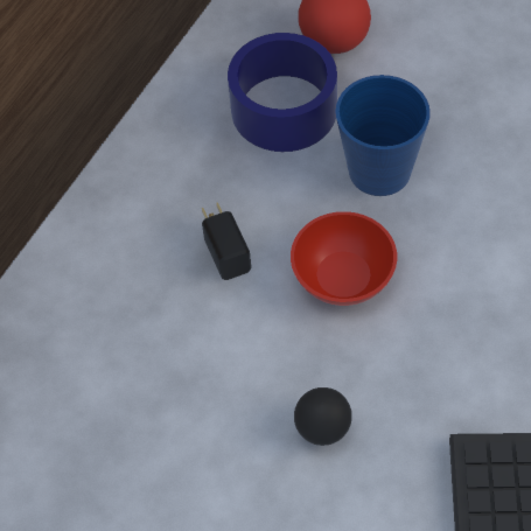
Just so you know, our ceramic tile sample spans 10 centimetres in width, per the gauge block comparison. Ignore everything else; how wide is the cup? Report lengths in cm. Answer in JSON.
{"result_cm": 7.2}

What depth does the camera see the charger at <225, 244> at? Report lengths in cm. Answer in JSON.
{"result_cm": 101.3}

